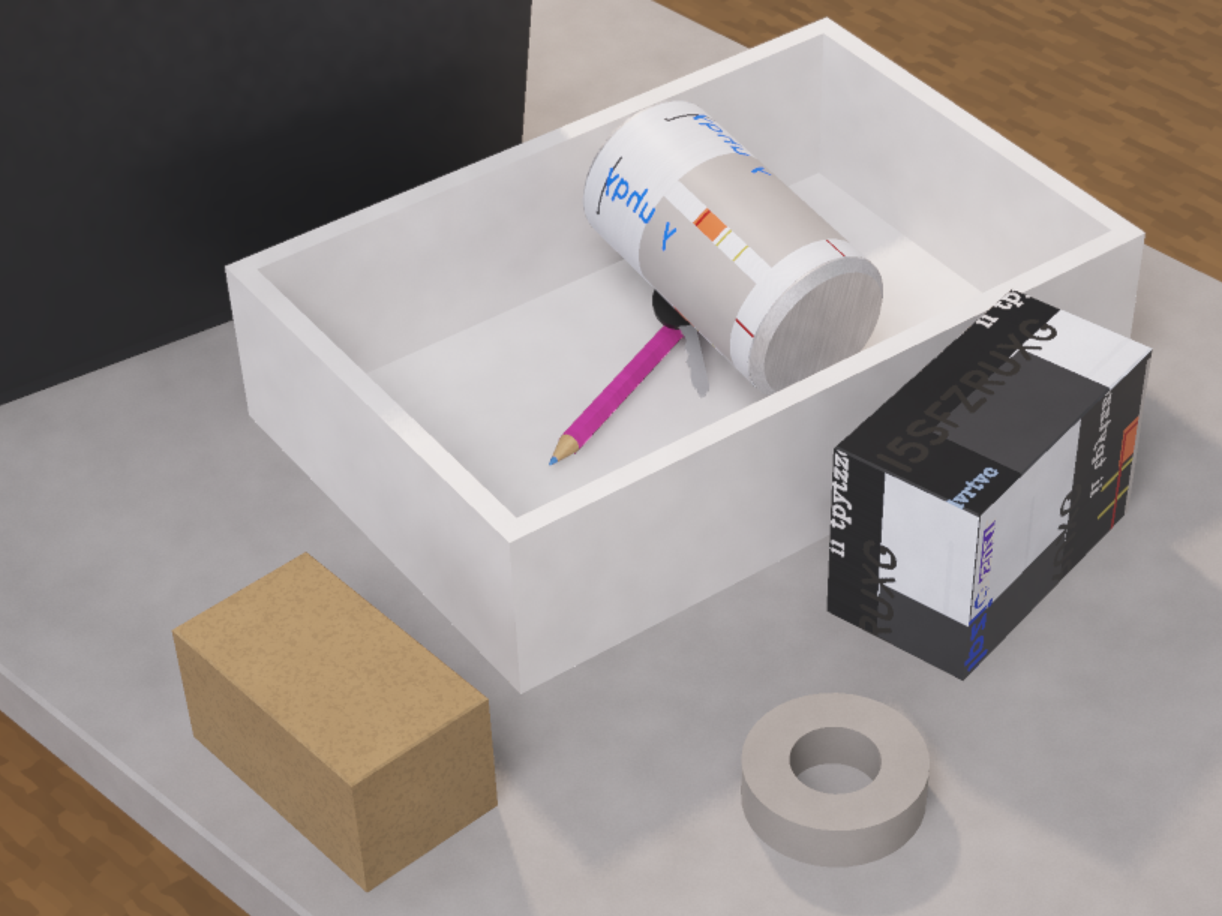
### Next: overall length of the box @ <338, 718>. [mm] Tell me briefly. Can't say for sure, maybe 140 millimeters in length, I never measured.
around 116 millimeters

